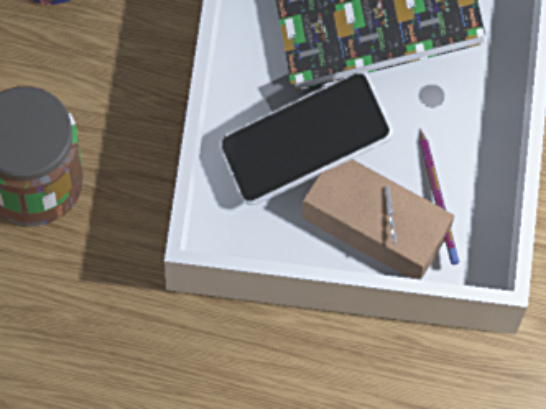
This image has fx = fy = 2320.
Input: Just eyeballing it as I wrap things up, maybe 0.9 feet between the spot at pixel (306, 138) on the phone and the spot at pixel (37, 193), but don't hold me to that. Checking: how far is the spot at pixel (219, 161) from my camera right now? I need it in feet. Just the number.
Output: 6.6
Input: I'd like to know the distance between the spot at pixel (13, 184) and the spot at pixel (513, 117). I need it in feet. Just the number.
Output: 1.5
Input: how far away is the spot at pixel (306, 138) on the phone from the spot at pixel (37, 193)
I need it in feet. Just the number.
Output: 0.8
